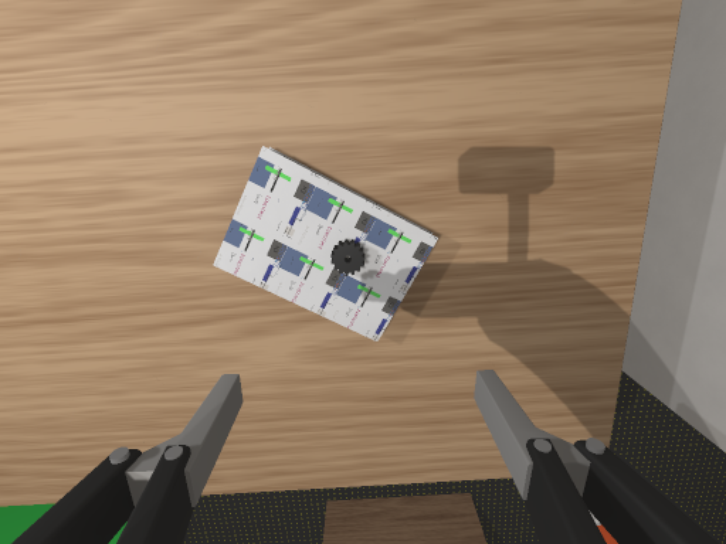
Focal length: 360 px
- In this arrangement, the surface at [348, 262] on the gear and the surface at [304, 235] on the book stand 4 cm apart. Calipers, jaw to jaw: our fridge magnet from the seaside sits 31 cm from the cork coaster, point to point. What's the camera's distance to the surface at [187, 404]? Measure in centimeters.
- 34.2 cm
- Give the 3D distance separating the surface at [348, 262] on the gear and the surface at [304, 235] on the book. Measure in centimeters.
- 4 cm
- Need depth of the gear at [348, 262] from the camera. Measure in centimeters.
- 26.7 cm
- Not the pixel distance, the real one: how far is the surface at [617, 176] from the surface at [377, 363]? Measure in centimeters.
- 24.8 cm
